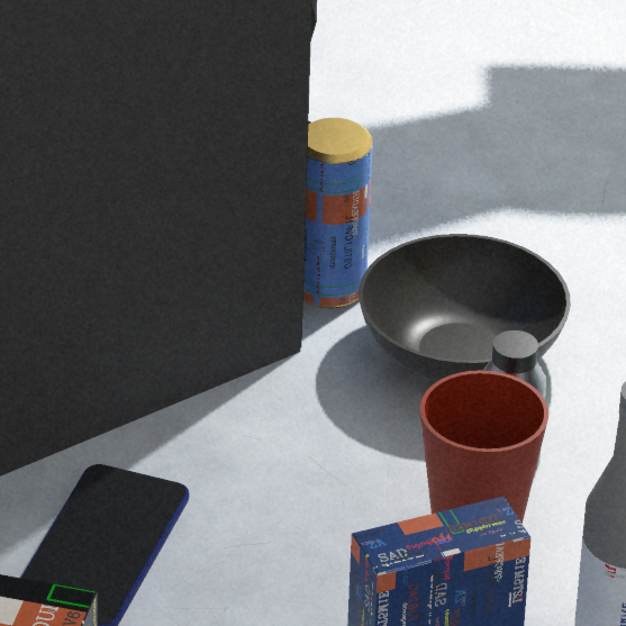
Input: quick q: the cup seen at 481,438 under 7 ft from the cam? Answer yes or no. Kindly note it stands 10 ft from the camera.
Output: no
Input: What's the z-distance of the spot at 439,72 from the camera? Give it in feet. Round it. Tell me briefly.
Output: Depth: 12 ft.
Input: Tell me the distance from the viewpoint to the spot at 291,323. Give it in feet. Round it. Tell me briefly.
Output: 10 ft.
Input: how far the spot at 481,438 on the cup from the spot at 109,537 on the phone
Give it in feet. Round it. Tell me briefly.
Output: 1 ft
